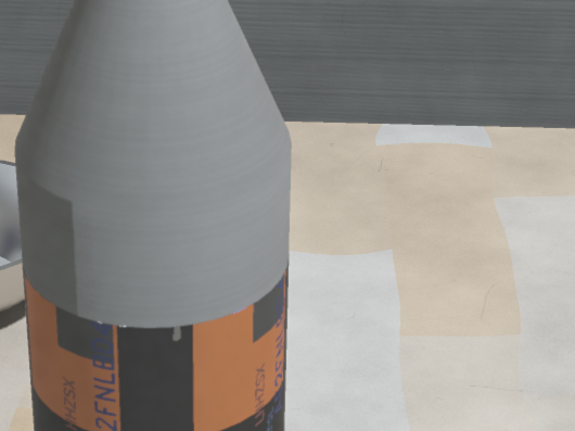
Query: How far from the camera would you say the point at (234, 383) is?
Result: 46.2 centimeters.
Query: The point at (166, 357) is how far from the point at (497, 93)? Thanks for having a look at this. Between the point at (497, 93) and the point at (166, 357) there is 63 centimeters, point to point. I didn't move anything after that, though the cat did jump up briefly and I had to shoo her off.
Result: 63 centimeters.
